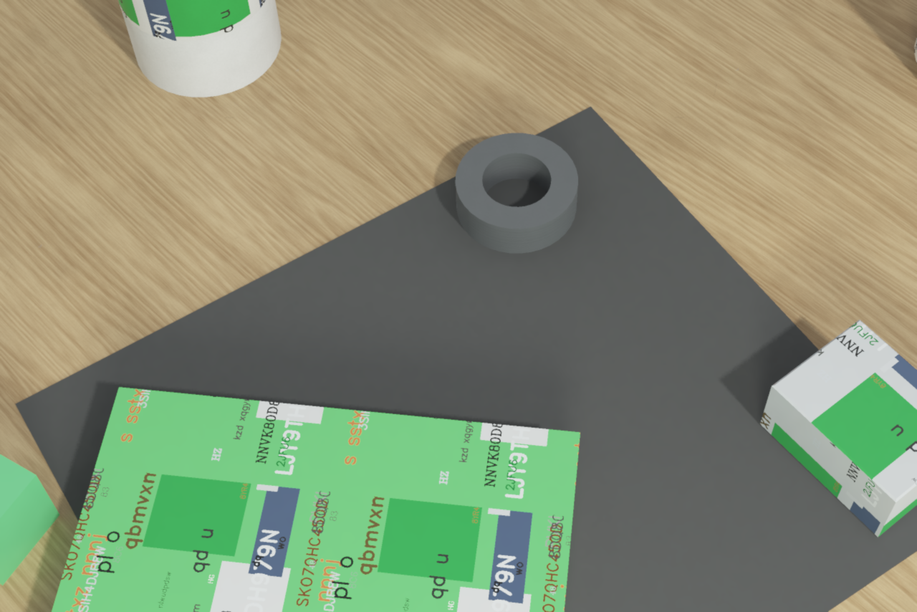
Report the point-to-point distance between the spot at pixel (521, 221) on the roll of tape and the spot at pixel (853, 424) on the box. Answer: about 17.4 cm
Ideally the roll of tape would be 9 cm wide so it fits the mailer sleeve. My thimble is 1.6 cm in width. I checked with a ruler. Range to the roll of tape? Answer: about 64.7 cm
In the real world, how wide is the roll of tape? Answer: about 5.6 cm
